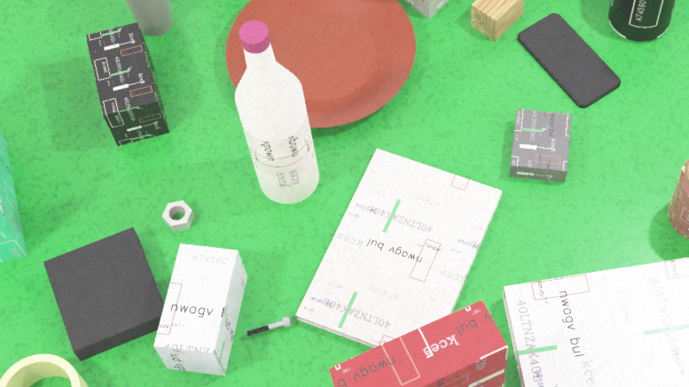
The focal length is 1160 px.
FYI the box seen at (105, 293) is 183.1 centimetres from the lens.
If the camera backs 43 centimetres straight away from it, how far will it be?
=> That comes to 226.1 centimetres.
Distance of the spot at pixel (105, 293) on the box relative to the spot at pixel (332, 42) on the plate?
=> Straight line: 60.3 centimetres.
